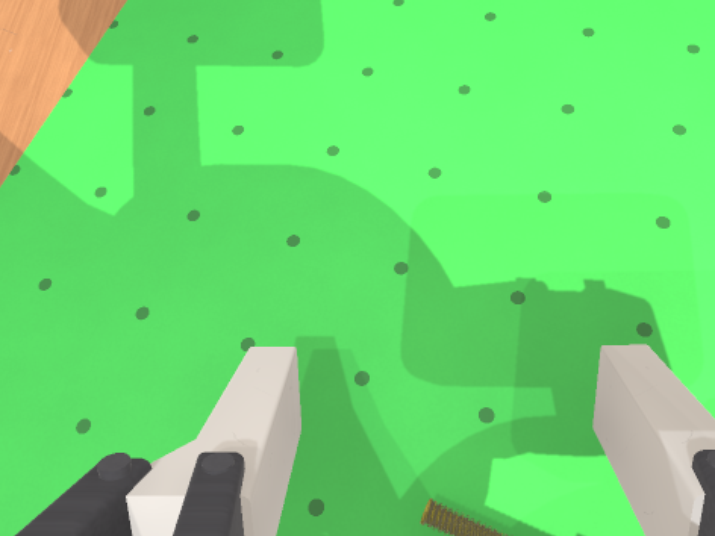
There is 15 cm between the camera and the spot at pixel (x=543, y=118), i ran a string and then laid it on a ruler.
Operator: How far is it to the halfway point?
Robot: 7.5 cm.
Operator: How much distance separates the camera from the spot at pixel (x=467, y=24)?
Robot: Approximately 16.6 cm.
